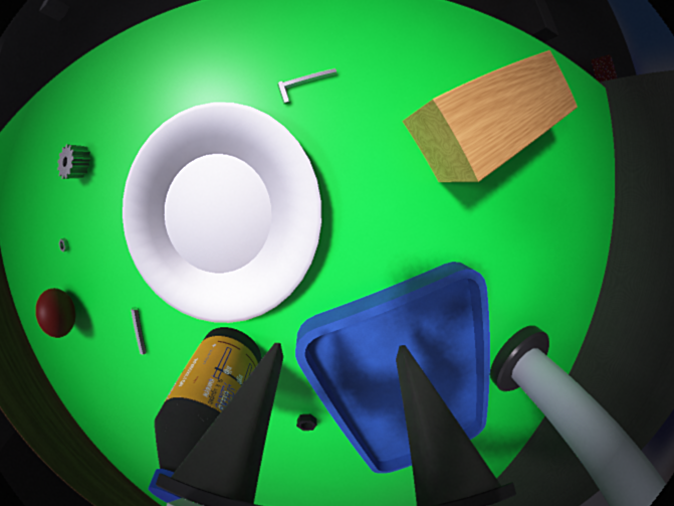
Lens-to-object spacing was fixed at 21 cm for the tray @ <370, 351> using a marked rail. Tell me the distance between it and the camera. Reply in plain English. Seen from the camera, the tray @ <370, 351> lies at a depth of 21 cm.
